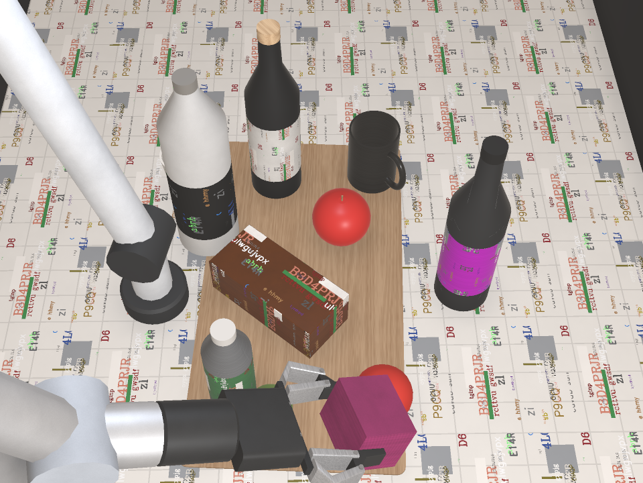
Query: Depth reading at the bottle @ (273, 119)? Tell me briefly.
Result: Somewhere near 1217 millimeters.
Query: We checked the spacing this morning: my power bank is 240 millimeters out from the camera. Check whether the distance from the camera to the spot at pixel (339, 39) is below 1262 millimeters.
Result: no
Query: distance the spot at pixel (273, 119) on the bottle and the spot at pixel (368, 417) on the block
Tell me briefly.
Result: I get 527 millimeters.
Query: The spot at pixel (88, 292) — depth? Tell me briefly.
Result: The depth is 1263 millimeters.
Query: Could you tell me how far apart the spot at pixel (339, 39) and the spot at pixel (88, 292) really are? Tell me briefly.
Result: About 633 millimeters apart.
